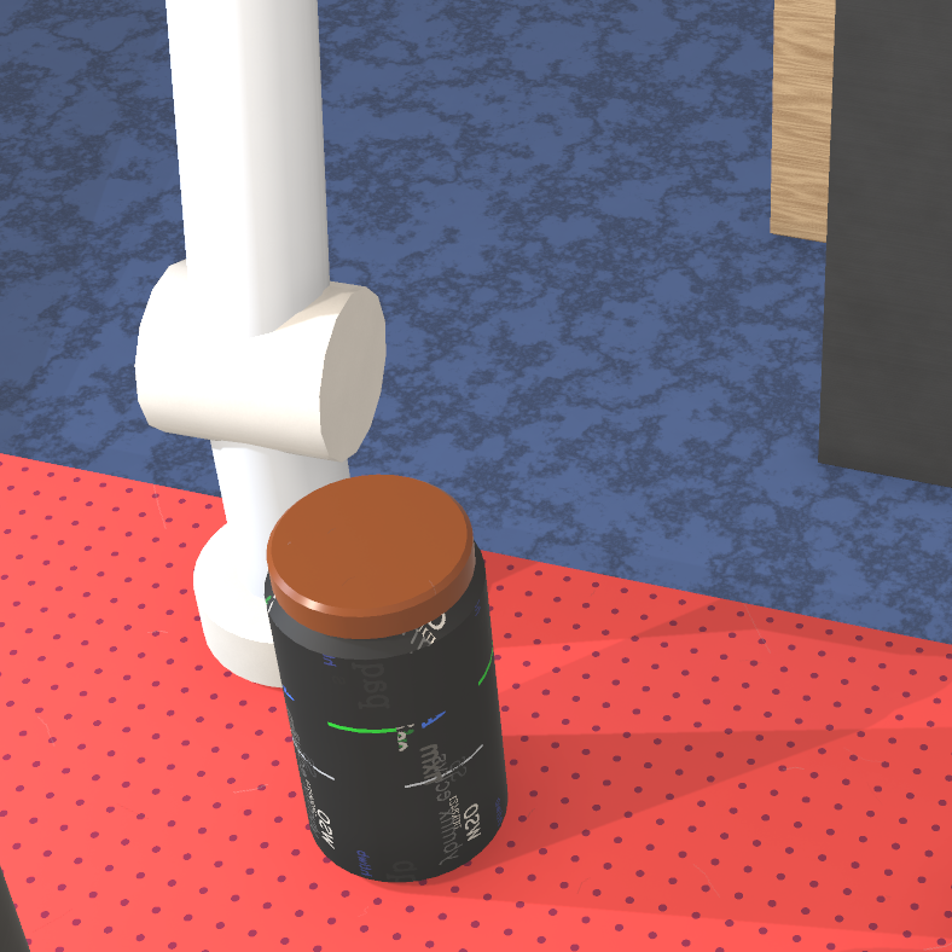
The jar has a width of 7.6 centimetres.
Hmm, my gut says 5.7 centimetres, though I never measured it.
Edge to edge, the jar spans 7.6 centimetres.
